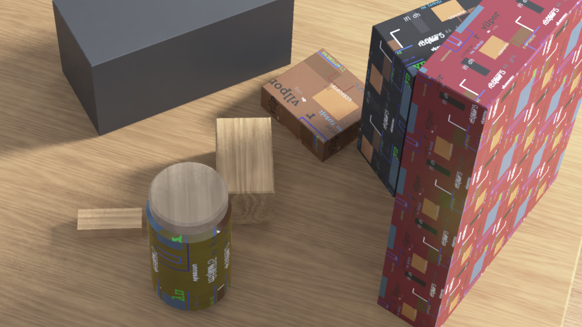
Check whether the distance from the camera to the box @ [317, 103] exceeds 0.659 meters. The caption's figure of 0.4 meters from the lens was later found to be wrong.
yes
